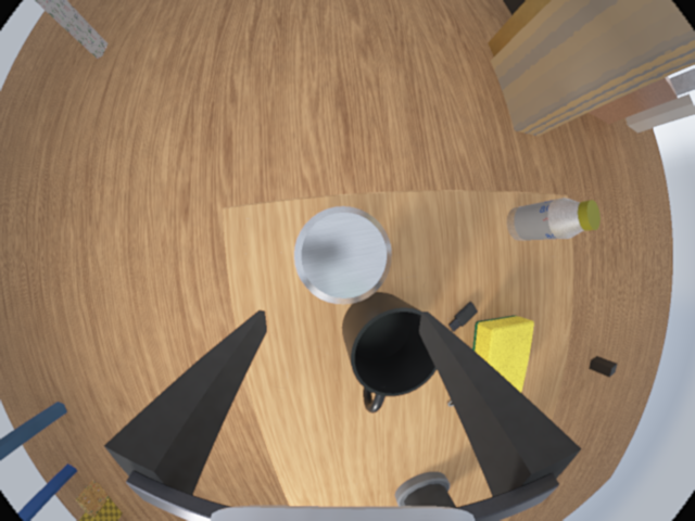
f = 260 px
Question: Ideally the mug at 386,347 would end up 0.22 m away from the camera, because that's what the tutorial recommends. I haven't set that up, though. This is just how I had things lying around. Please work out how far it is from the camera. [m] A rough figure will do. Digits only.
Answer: 0.27

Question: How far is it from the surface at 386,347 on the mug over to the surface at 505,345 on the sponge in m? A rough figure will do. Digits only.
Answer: 0.14

